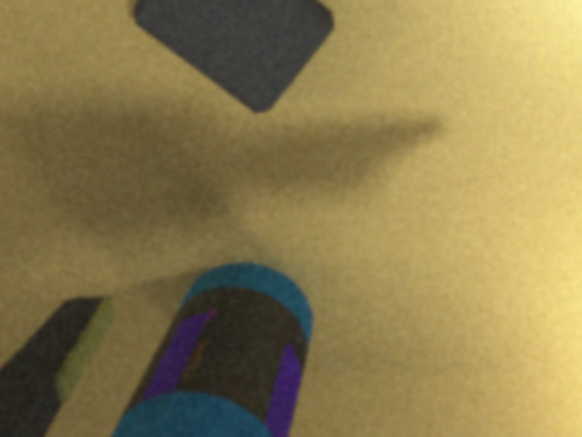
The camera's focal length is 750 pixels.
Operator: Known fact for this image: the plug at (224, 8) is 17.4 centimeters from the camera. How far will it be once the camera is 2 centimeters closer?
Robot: 15.4 centimeters
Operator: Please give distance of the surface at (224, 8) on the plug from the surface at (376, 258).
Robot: About 8 centimeters
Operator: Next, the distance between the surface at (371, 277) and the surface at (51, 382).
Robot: About 12.9 centimeters
